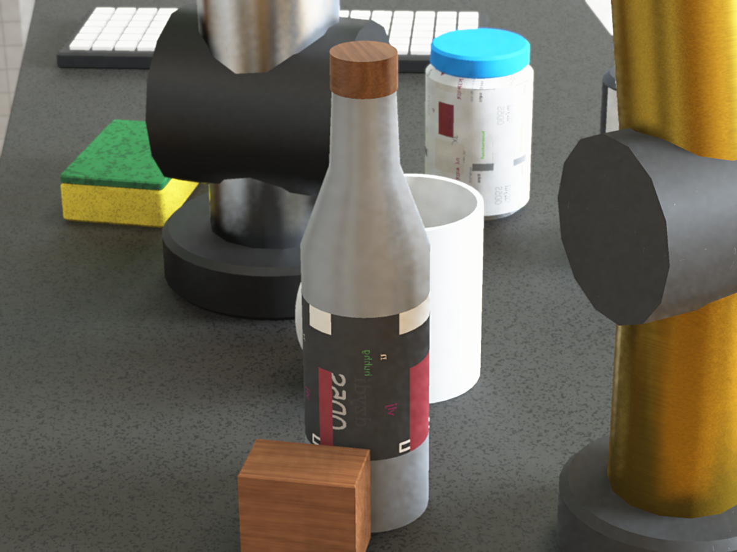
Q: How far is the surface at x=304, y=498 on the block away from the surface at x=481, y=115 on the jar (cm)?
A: 41.8 centimetres.
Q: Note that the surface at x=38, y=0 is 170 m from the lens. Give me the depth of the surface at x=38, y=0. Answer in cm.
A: About 167.6 centimetres, going by the photo. Is 170 m a typo?
